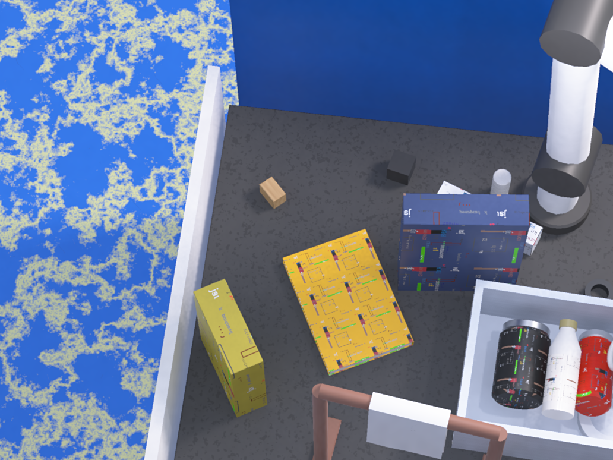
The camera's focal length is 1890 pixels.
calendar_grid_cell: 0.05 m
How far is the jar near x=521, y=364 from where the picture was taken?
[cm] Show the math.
Actual size ≈ 15.1 cm
Edges: (515, 408), (527, 319)
Apparent size = √((527 − 515)² + (408 − 319)²) = 90 px
Distance = focal length × actual size ÷ apparent size = 1890 × 15.1 ÷ 90 = 317.1 cm
